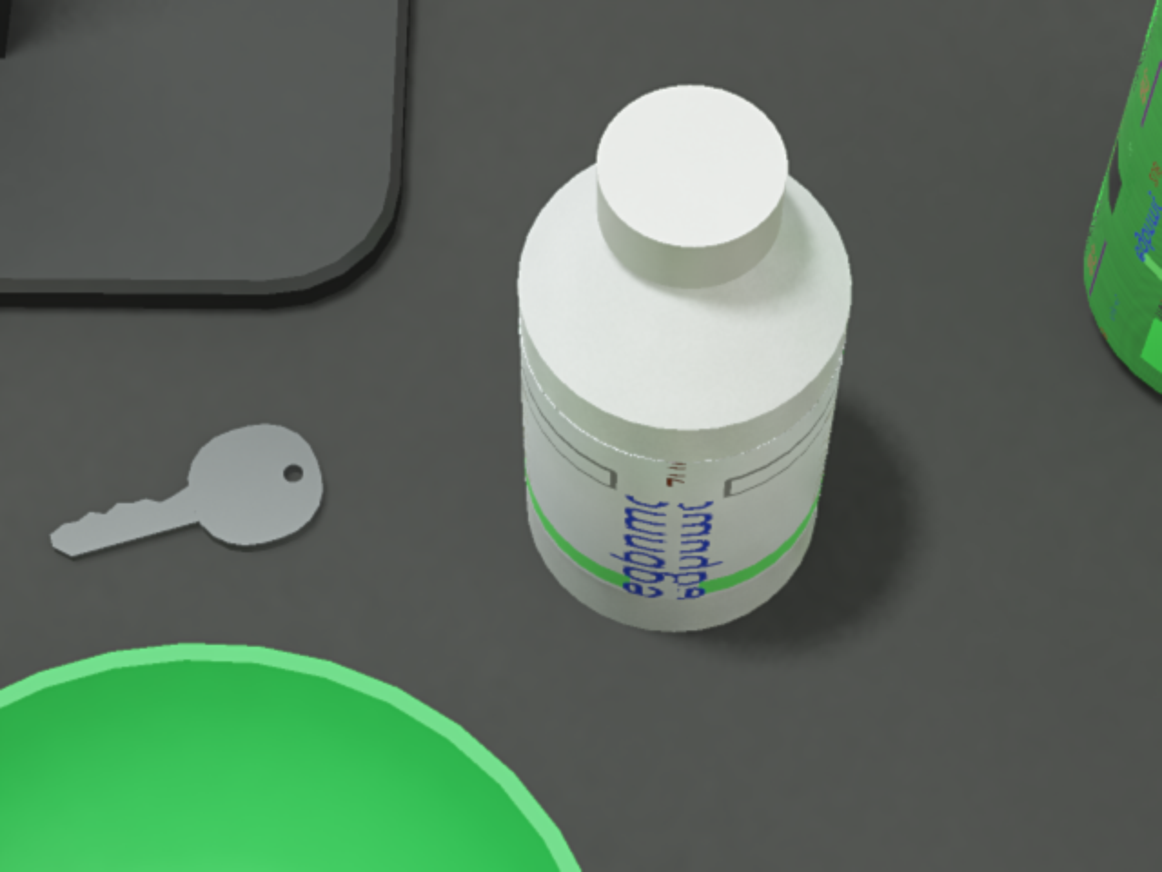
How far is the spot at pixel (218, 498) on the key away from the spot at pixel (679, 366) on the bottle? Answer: approx. 12.5 cm
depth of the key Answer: approx. 55.7 cm
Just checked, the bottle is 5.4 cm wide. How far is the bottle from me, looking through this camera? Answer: approx. 46.8 cm
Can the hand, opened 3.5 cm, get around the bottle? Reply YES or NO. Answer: NO
